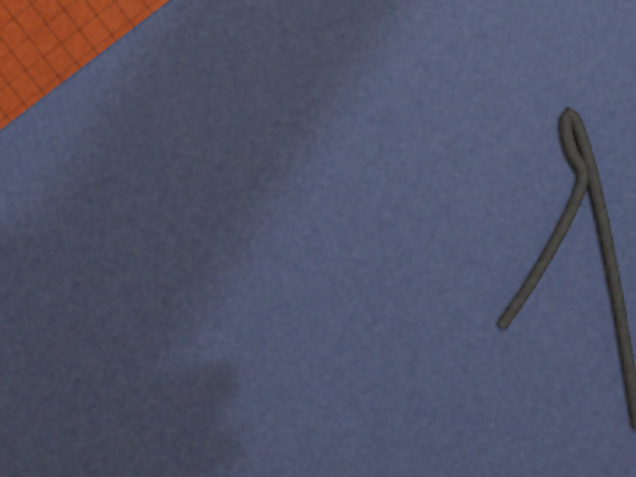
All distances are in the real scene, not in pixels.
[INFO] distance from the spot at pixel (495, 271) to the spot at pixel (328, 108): 4.9 inches
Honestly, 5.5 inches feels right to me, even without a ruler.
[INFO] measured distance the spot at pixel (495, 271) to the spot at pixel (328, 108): 4.9 inches
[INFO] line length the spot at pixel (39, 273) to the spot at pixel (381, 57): 8.7 inches
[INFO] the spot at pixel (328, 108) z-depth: 16 inches
